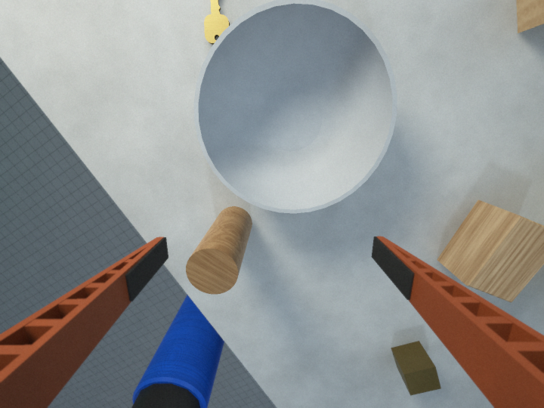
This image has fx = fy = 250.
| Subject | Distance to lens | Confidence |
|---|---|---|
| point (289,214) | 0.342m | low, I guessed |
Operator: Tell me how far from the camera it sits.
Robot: Seen from the camera, point (289,214) lies at a depth of 0.243m.
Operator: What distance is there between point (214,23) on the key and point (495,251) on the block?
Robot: The straight-line distance between point (214,23) on the key and point (495,251) on the block is 0.284m.
